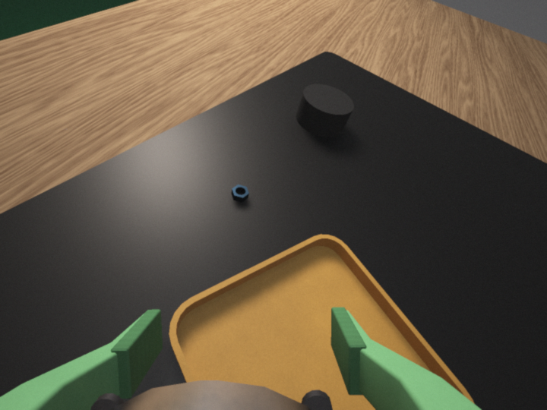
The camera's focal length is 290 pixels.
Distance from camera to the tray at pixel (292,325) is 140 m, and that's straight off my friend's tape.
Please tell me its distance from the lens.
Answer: 140 m can't be right. It looks like about 137 mm.
